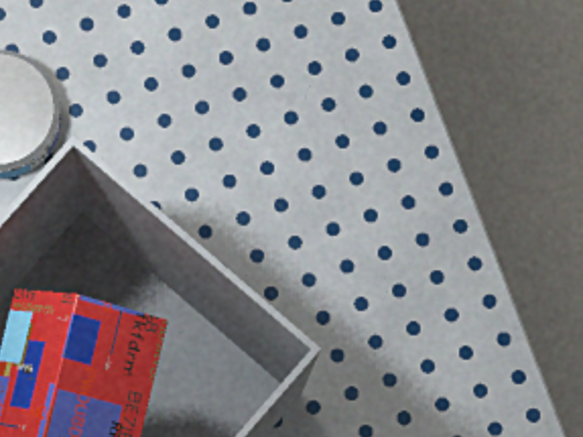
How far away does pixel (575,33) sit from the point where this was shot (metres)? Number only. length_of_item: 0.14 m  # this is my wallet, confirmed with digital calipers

2.64

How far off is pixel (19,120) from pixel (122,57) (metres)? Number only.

0.09

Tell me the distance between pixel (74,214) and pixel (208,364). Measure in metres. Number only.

0.14

